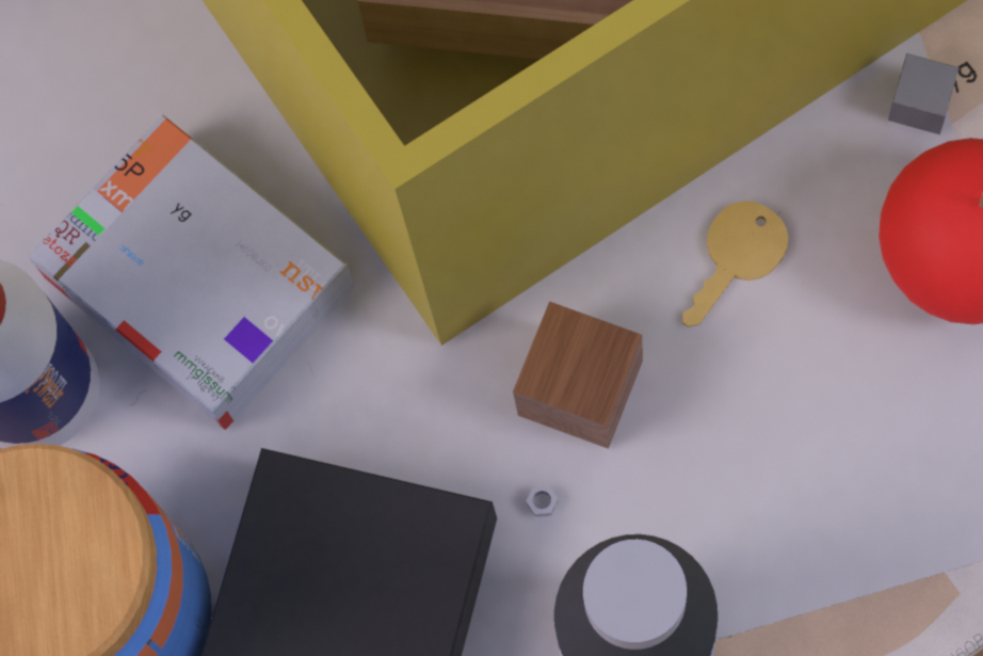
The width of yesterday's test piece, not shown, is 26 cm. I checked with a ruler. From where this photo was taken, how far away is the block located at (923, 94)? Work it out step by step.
Actual size: about 1.9 cm
Edge pixels: (896, 86), (949, 101)
Size in the image = sqrt((949 - 896)^2 + (101 - 86)^2) = 55 px
Focal length: about 2560 px
Depth = focal length * actual size / size in the image = 2560 * 1.9 / 55 = 88.4 cm
